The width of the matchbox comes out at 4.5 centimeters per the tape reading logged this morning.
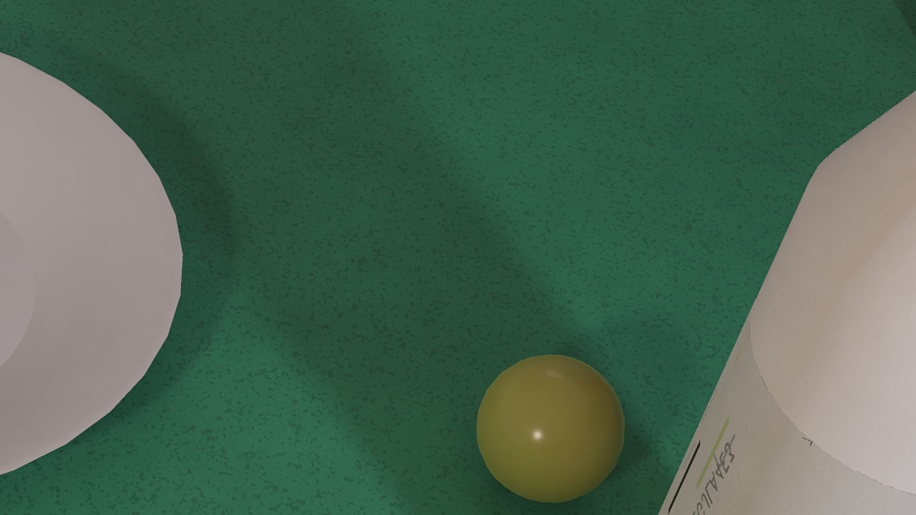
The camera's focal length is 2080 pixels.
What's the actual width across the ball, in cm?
About 4.2 centimeters
